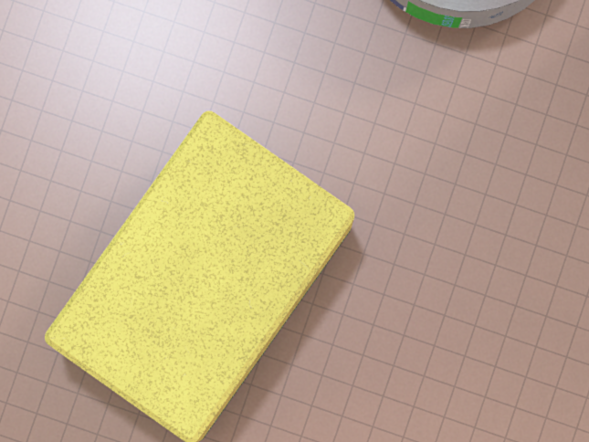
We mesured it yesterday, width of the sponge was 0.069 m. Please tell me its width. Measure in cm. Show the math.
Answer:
True size = 6.9 cm (your figure)
So the width is 6.9 cm.
